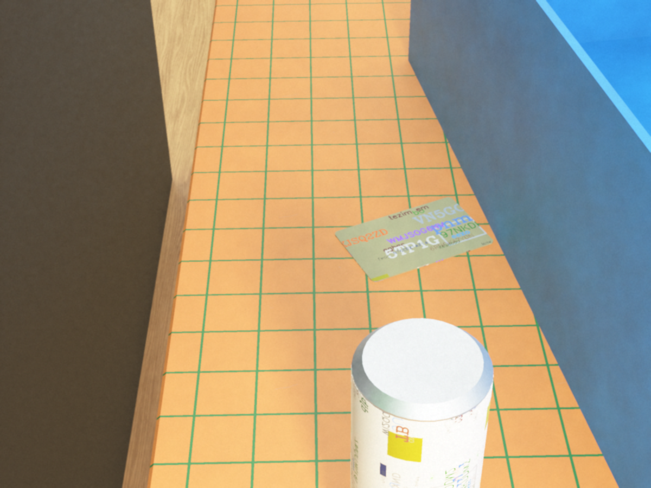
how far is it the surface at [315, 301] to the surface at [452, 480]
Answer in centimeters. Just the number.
23.3
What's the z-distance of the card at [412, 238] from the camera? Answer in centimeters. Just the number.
66.6
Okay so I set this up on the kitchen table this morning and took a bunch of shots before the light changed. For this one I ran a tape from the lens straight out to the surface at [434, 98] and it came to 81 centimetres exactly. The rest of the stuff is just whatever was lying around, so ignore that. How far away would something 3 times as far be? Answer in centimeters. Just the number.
243
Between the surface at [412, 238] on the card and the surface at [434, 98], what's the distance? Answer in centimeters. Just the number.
16
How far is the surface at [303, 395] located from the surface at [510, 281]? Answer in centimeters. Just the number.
15.8
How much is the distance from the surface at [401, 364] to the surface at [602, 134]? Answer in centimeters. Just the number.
17
